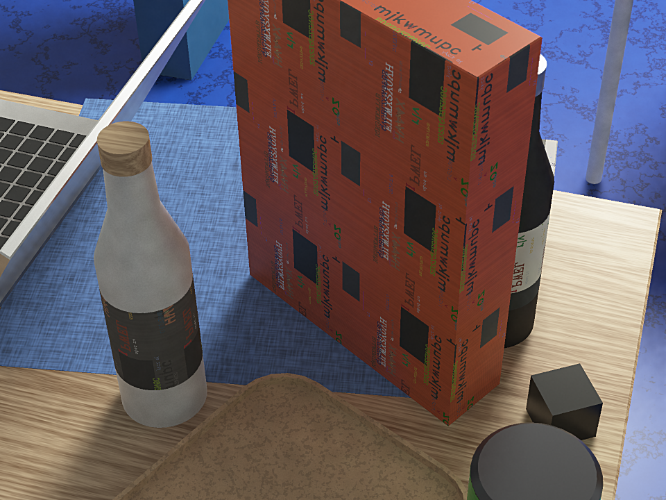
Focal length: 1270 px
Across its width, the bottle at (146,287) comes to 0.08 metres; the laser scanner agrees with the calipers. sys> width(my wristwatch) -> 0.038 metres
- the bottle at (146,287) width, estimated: 0.08 metres
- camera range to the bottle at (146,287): 1.069 metres
